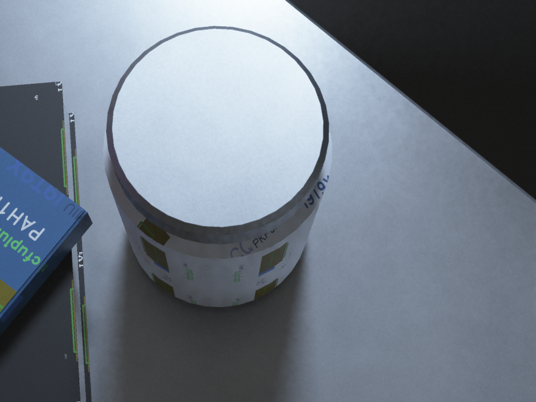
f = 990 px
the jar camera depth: 11.4 inches.
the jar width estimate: 2.8 inches.
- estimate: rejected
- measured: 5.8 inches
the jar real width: 5.8 inches.
